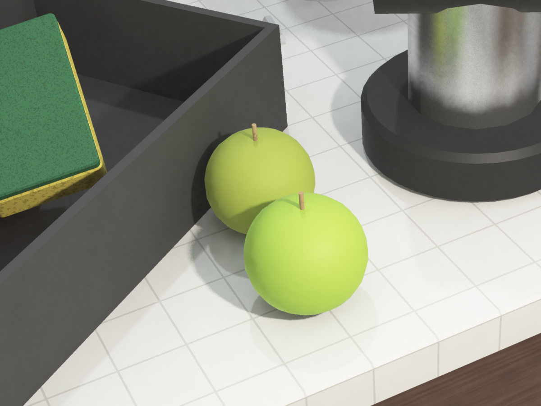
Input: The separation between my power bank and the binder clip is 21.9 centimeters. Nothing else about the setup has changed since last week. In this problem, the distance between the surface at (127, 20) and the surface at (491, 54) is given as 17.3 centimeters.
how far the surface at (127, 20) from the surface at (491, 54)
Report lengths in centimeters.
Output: 17.3 centimeters
